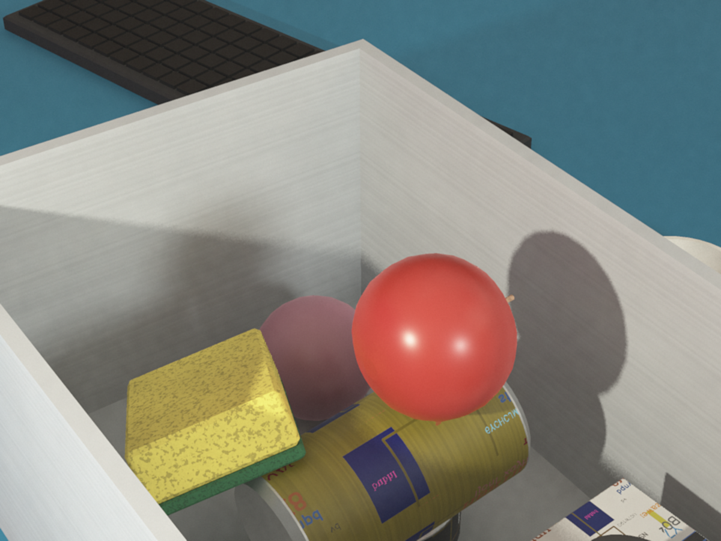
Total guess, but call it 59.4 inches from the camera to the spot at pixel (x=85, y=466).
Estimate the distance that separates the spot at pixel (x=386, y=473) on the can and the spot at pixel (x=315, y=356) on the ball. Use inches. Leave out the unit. 5.2
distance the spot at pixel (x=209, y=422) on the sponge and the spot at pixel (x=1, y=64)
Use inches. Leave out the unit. 23.7
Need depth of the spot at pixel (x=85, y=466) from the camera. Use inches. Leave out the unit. 19.7
